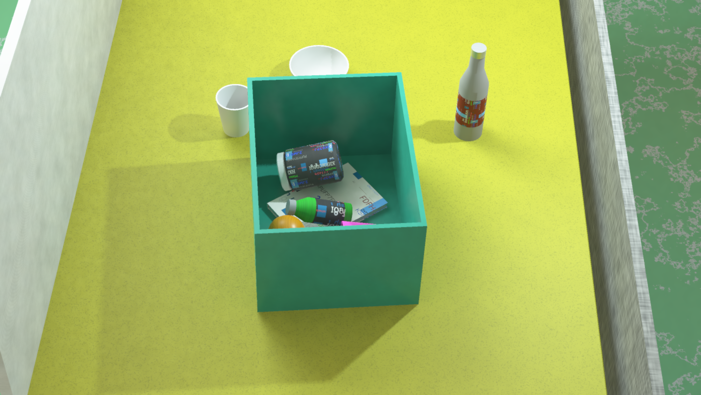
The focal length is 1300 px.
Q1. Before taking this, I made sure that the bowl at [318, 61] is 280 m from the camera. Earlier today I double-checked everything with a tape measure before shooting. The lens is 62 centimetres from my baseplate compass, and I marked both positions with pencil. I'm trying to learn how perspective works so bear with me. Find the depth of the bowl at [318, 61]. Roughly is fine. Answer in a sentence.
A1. It looks closer to 285 centimetres, so I'd double-check that 280 m.

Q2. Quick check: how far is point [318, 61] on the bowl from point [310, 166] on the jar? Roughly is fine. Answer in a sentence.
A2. It's about 40 centimetres.

